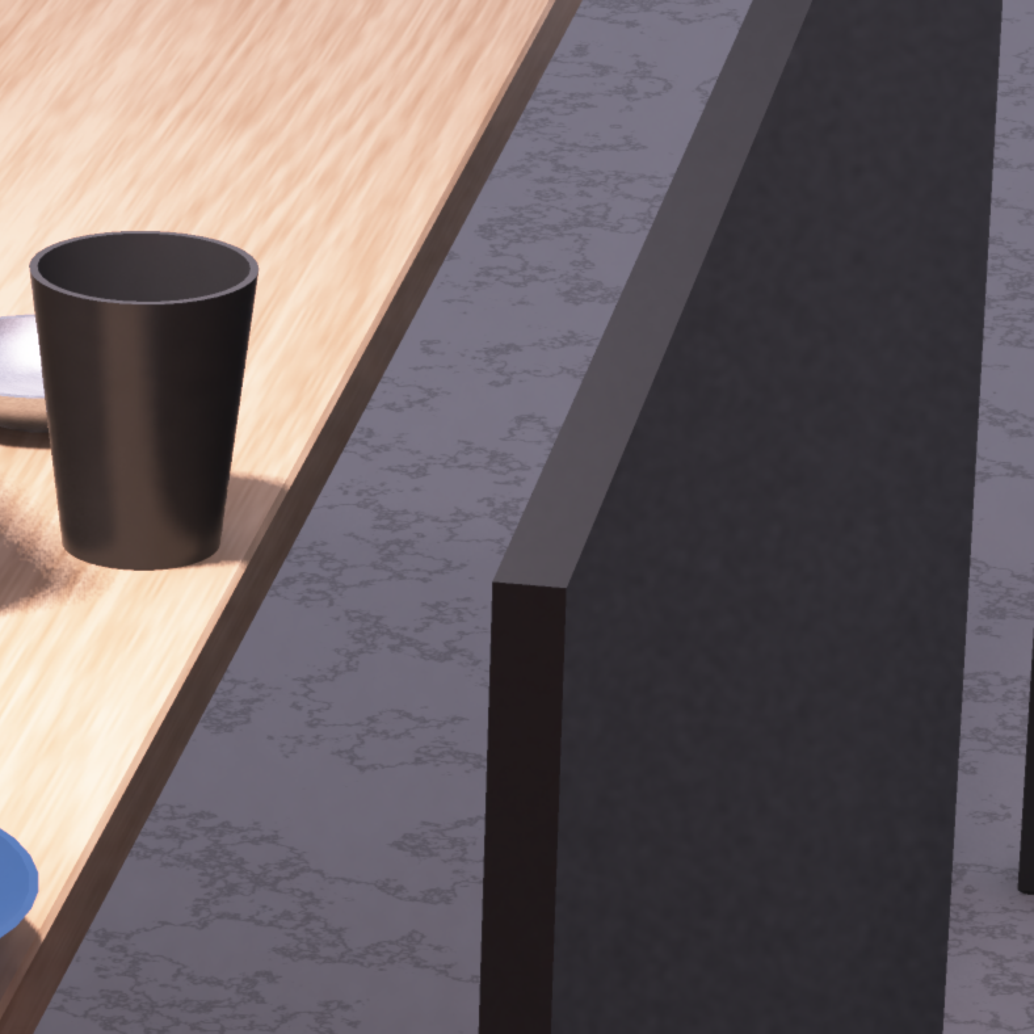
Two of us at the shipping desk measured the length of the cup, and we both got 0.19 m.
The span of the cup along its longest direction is 0.19 m.
